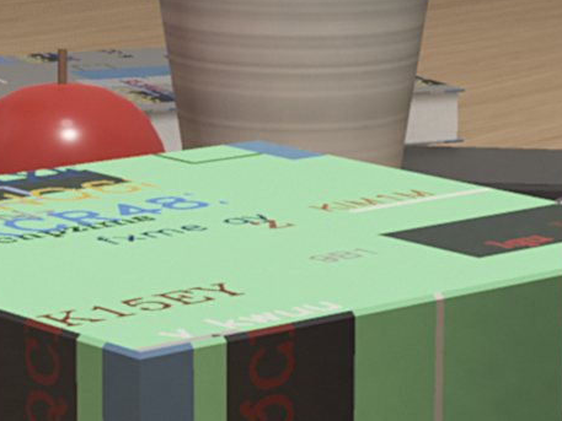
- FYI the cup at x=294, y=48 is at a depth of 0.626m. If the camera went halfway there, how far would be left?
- 0.313m
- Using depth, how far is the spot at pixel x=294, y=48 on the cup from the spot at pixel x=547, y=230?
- 0.263m
